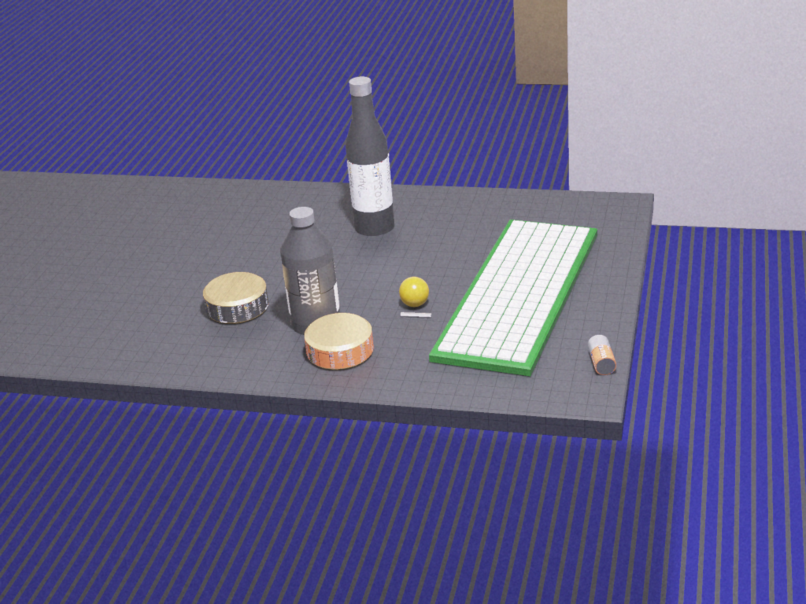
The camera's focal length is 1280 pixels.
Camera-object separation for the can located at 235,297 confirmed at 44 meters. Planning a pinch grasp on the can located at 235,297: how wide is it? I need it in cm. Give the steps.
44 meters can't be right, so I'll go by the picture.
Distance from the camera ≈ 170.6 cm
Opposite edges: (205, 303), (267, 292)
Size in pixels = √((267 − 205)² + (303 − 292)²) = 63 px
Actual size = distance from the camera × size in pixels / focal length = 170.6 × 63 / 1280 = 8.4 cm
